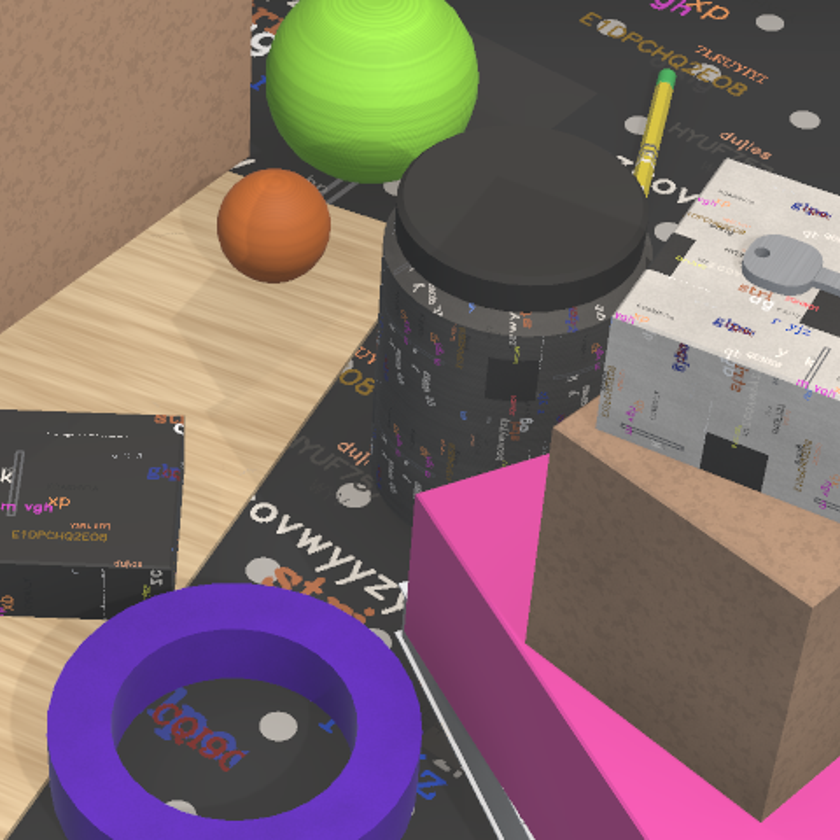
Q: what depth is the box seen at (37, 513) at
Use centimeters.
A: about 86.4 centimetres
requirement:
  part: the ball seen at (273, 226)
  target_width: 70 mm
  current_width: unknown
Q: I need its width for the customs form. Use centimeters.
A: about 4.1 centimetres
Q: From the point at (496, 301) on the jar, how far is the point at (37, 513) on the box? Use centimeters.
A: about 16.9 centimetres
